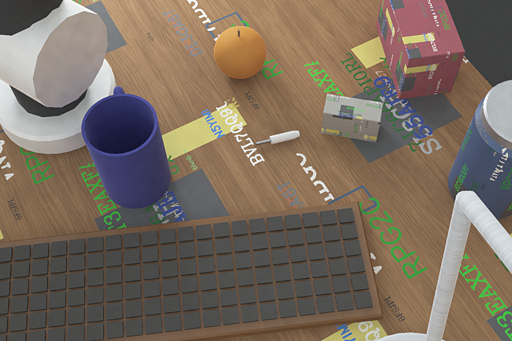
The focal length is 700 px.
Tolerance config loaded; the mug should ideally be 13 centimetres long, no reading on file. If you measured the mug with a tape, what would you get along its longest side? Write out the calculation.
Distance from the camera ~ 74.7 cm
Edges: (107, 96), (152, 203)
Span in pixels = sqrt((152 - 107)**2 + (203 - 96)**2) = 116 px
Physical span = distance from the camera * span in pixels / focal length = 74.7 * 116 / 700 = 12.4 cm
